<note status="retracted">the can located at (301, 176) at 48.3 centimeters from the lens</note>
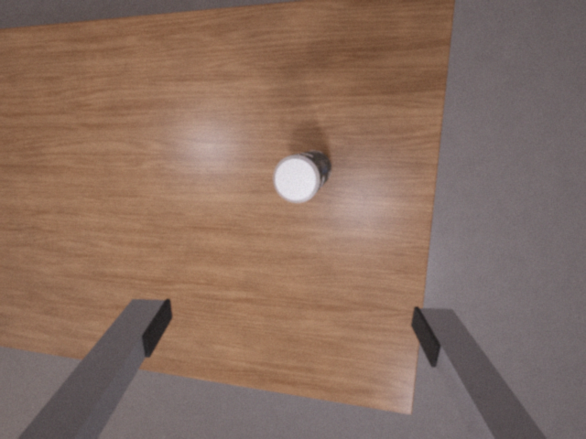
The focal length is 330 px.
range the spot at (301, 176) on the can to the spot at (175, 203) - 28.5 centimeters
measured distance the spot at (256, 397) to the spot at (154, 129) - 162.1 centimeters
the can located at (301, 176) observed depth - 35.4 centimeters
